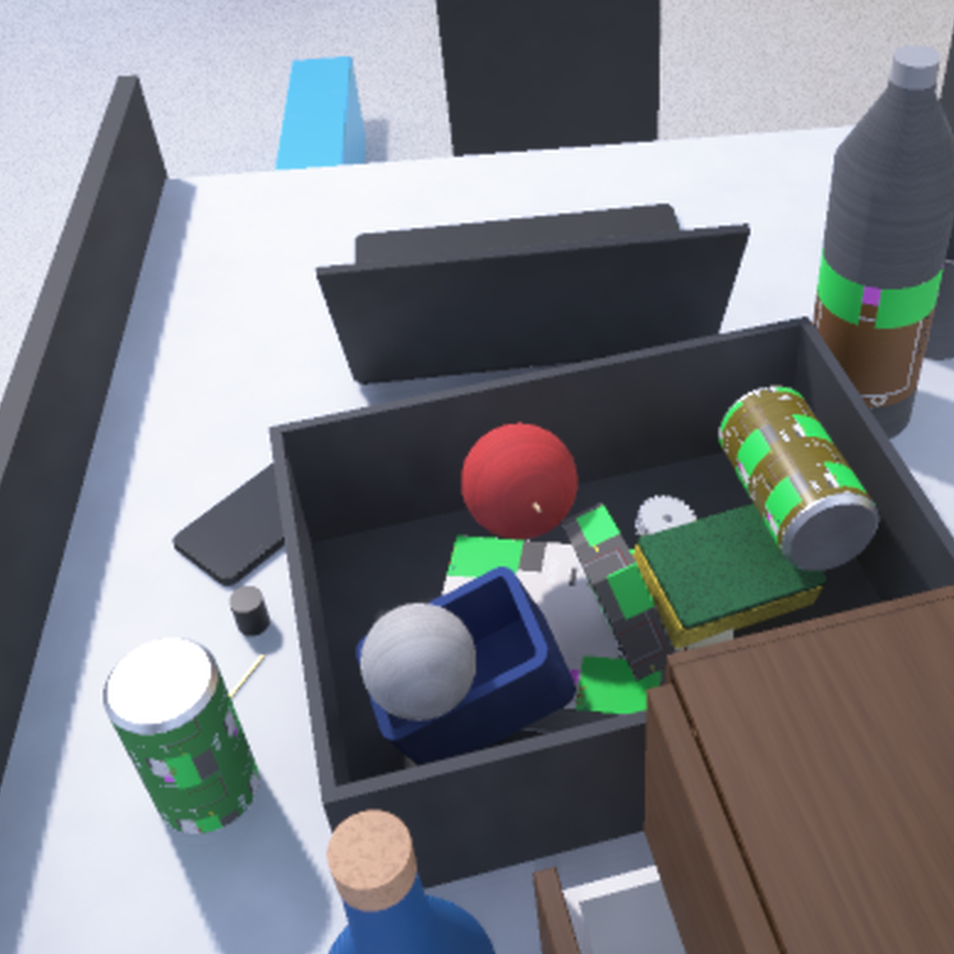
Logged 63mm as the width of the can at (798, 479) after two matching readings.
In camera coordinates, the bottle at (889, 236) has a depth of 860mm.
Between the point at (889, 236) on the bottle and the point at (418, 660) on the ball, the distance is 436mm.
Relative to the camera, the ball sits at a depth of 694mm.
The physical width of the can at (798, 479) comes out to 63mm.
